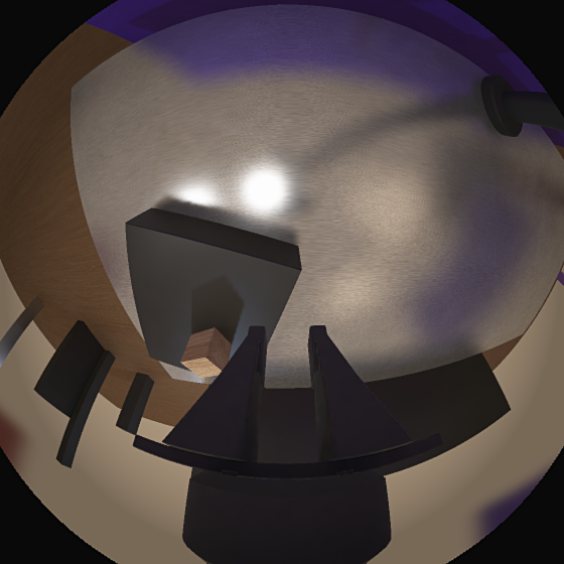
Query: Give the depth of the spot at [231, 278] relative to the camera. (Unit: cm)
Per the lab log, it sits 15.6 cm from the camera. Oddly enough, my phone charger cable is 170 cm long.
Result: The depth is 15.6 cm.
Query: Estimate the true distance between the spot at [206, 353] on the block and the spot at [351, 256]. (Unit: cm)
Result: I get 16.5 cm.
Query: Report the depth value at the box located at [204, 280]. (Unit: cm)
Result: 15.7 cm.
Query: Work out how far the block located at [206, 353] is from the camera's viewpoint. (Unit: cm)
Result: It's 16.4 cm away.
